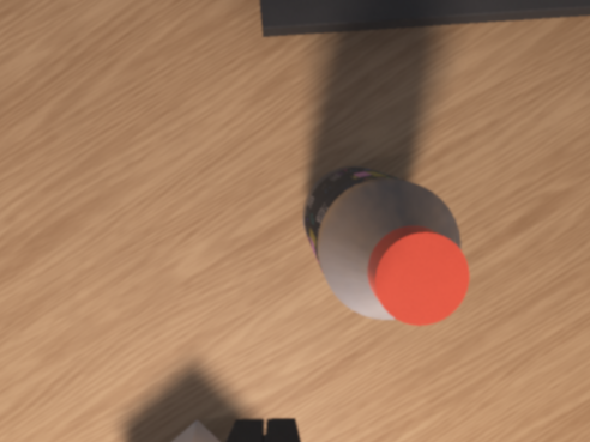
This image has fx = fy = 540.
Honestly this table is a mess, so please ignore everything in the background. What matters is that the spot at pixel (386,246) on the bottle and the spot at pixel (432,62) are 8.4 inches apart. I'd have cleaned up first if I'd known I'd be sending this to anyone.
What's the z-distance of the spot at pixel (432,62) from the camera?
It's 15.2 inches away.

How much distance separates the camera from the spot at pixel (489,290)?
The depth is 16.4 inches.

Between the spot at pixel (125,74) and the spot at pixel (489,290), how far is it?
It comes to 12.3 inches.

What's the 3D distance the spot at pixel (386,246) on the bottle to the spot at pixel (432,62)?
Straight line: 8.4 inches.

